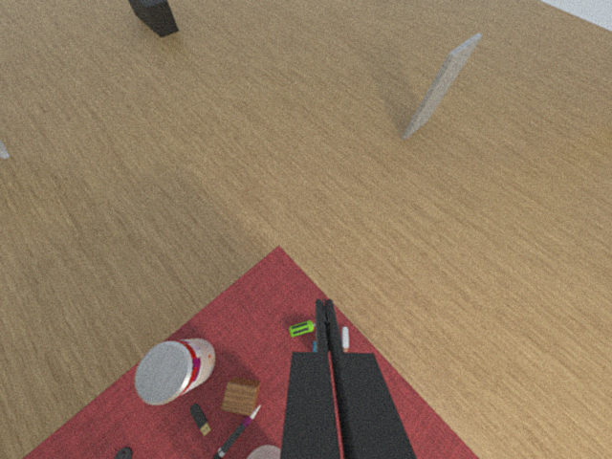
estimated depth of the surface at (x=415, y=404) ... 39.3 centimeters.
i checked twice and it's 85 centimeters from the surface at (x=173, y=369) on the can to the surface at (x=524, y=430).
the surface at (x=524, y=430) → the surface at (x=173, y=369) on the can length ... 85 centimeters.
